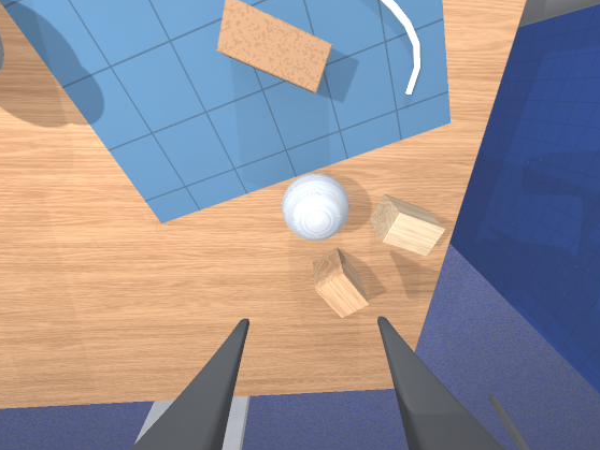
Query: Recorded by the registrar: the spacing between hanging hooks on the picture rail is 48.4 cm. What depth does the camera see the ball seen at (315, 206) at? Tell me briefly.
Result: 18.1 cm.
